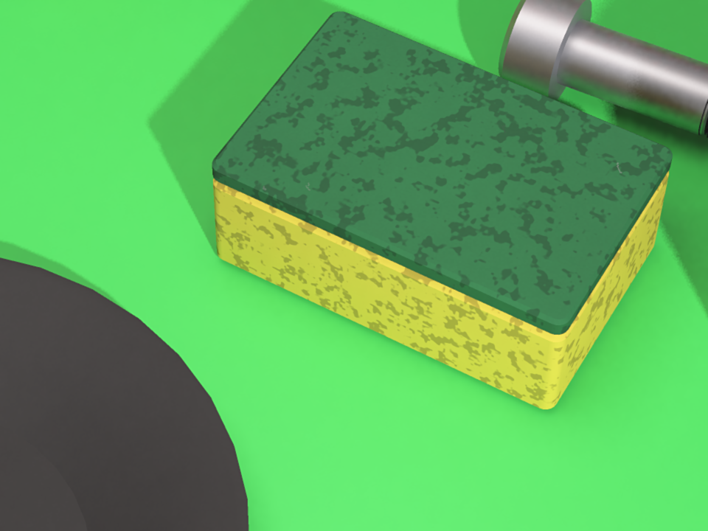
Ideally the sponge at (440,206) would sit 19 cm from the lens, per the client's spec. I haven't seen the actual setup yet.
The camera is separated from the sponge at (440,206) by 53.3 cm.
